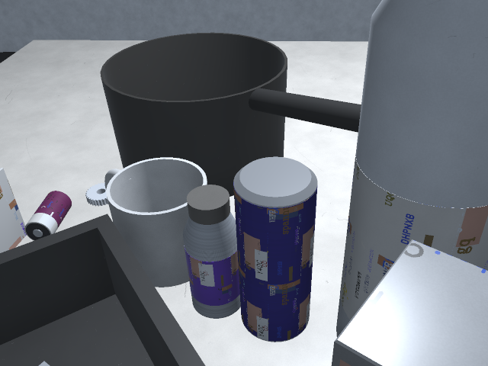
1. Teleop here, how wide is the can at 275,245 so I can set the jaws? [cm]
Approximately 5 centimeters
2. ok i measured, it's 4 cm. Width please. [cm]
4 centimeters
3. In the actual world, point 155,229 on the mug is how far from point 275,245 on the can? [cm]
Approximately 9.1 centimeters
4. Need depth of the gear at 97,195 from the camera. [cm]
Approximately 40.8 centimeters
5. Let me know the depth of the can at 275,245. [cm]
Approximately 24.1 centimeters
